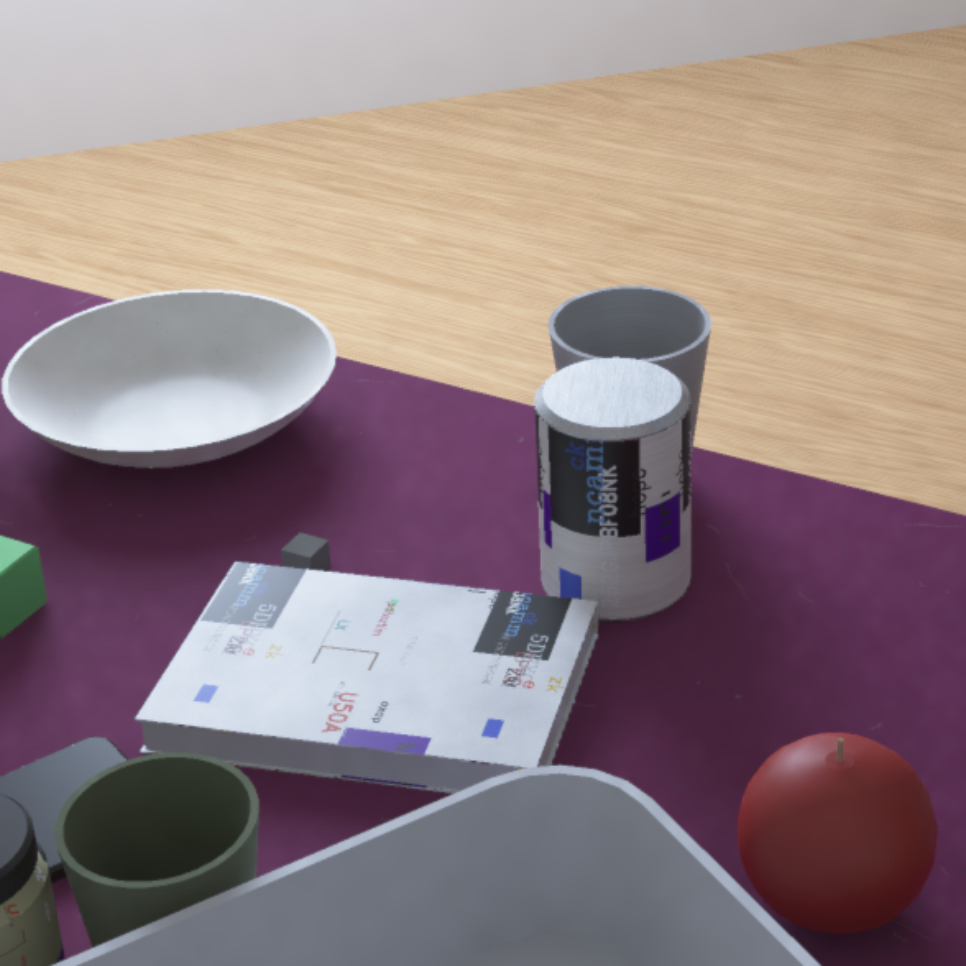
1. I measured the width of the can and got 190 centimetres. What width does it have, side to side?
Roughly 7.2 centimetres. The 190 centimetres figure must have the wrong number or unit.
